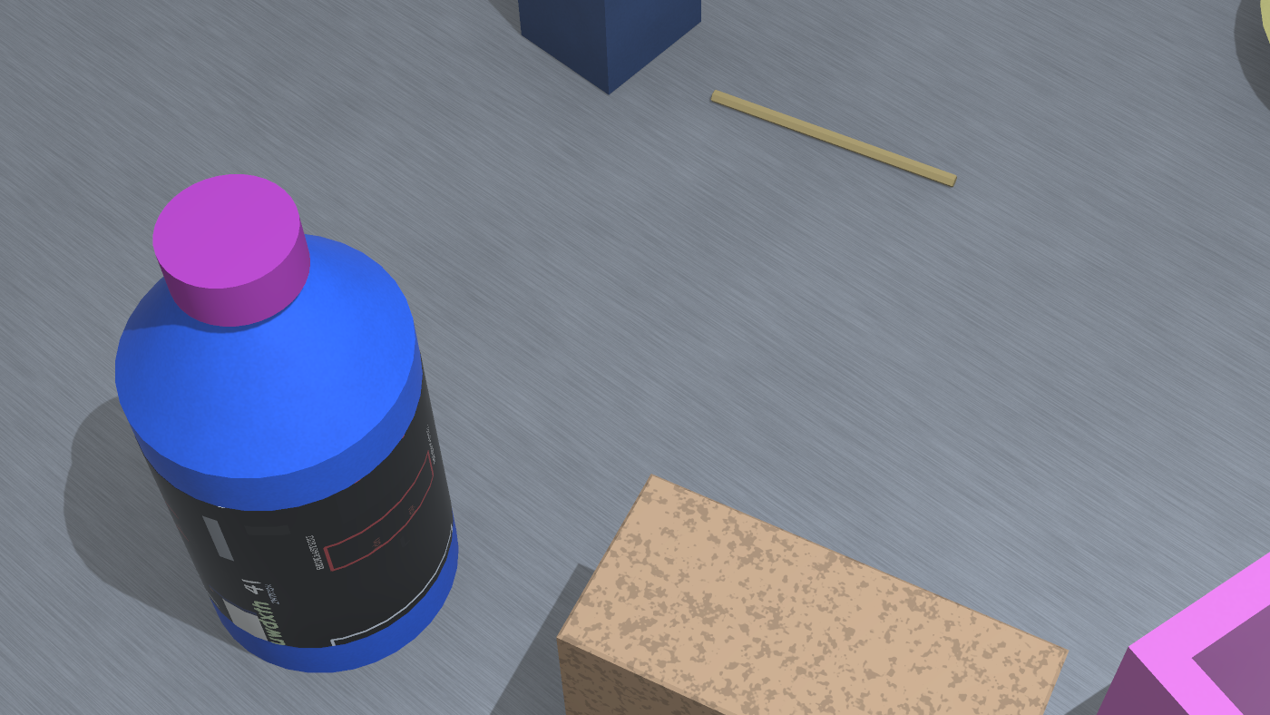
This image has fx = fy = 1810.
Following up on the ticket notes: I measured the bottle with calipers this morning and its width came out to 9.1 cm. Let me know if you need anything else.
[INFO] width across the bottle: 9.1 cm
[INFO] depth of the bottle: 53.7 cm
